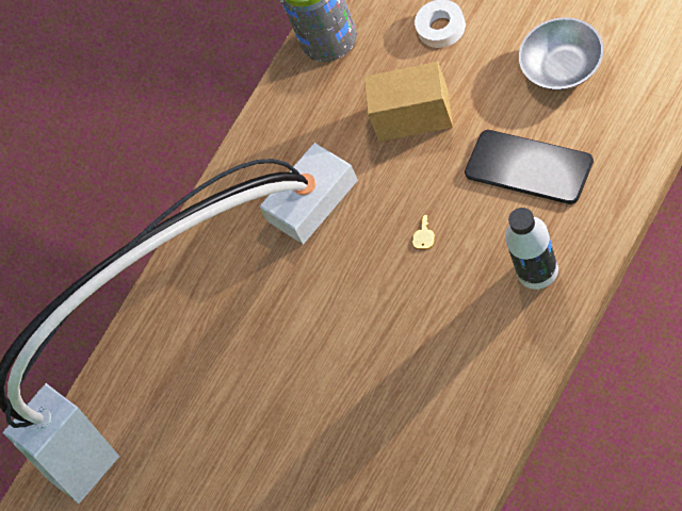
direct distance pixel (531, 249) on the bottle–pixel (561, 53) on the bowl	1.2 ft
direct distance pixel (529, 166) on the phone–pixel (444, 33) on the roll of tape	0.8 ft
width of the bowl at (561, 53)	0.3 ft
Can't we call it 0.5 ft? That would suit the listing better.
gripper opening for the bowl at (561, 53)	0.3 ft
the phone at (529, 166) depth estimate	8.4 ft
